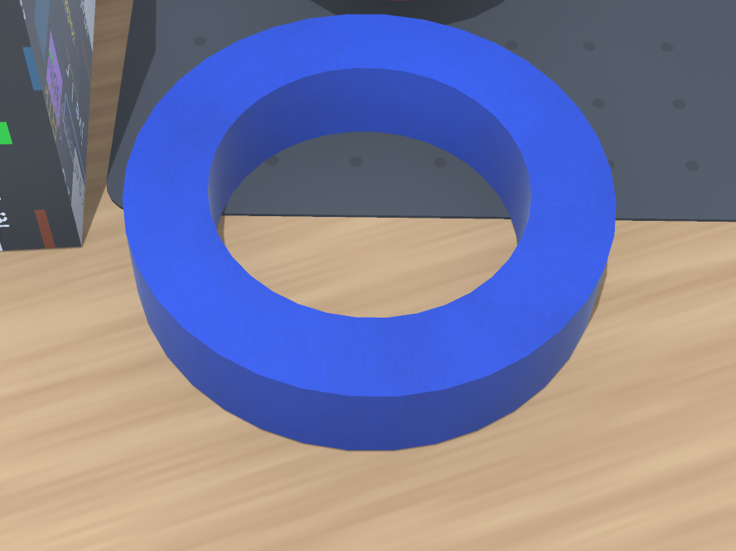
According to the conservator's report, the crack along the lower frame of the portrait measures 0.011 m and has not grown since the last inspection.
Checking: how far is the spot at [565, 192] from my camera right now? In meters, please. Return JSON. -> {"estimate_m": 0.298}
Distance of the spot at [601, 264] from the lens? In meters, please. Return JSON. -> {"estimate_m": 0.286}
